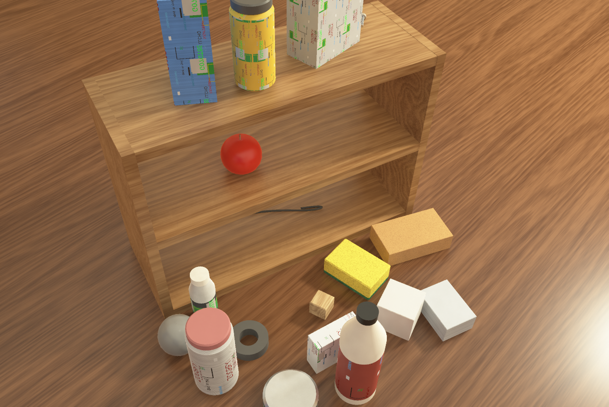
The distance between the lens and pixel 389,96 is 110 cm.
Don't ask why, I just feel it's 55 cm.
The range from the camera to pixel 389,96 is 110 cm.
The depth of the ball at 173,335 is 93.6 cm.
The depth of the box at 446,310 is 100.6 cm.
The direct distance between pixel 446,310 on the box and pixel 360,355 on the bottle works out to 24.8 cm.
